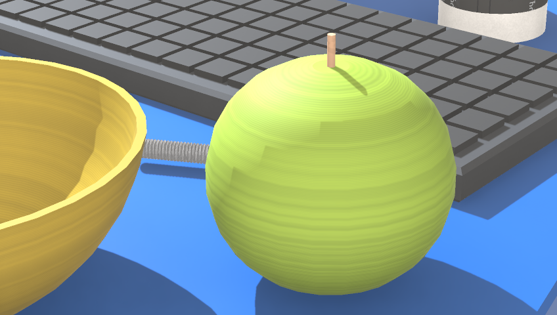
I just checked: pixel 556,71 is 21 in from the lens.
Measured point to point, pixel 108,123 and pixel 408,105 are 4.2 in apart.
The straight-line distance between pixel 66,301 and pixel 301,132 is 3.8 in.
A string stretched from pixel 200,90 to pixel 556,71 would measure 5.8 in.
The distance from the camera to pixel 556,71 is 21 in.
